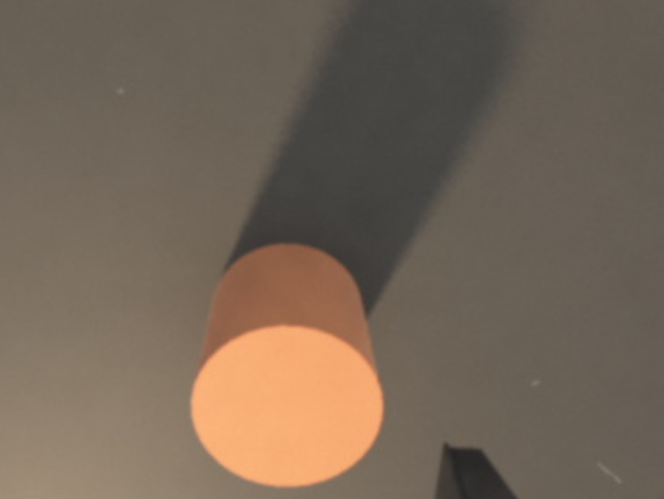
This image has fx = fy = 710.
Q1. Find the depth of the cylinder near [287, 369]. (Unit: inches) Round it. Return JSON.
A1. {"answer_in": 6}

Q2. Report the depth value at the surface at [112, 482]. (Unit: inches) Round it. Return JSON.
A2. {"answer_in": 8}

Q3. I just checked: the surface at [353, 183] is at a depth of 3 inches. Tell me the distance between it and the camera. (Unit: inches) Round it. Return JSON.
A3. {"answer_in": 3}

